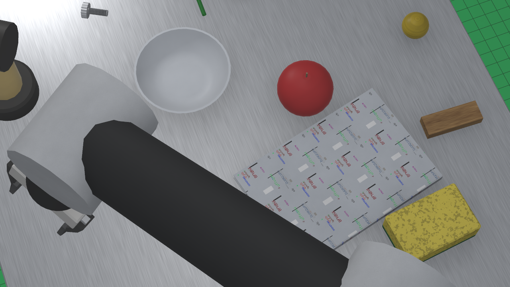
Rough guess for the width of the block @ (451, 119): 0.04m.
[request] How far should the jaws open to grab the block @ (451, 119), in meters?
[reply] It's about 0.03m across.
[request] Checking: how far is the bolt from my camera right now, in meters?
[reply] About 1.49m from the camera.
